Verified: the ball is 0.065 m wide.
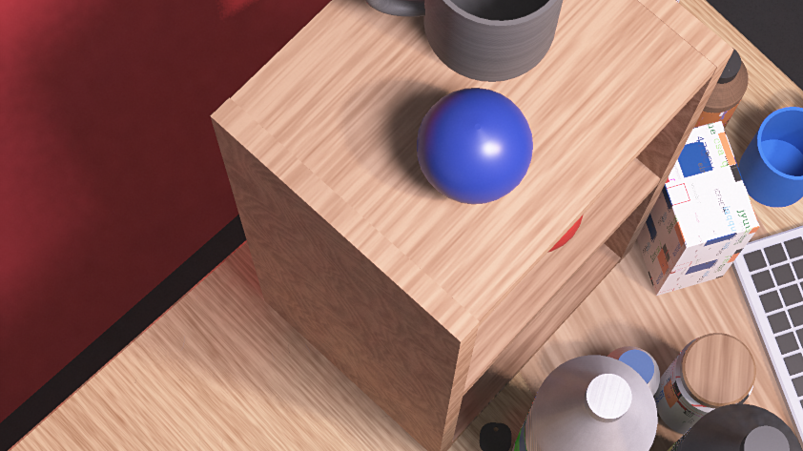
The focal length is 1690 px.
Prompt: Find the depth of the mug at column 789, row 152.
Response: about 1.505 m

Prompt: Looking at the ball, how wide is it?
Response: 0.065 m

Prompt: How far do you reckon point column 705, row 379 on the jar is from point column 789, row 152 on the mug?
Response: about 0.286 m

